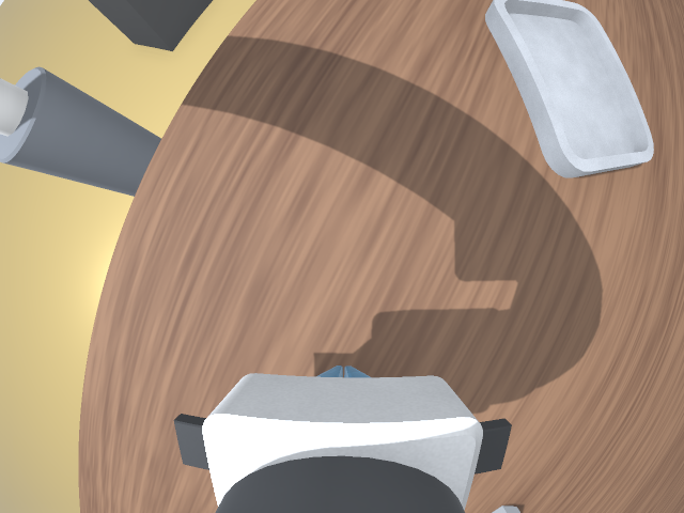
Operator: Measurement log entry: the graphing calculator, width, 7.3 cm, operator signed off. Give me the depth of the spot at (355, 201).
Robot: About 15.2 cm
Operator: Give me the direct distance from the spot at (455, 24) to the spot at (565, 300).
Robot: About 18.2 cm
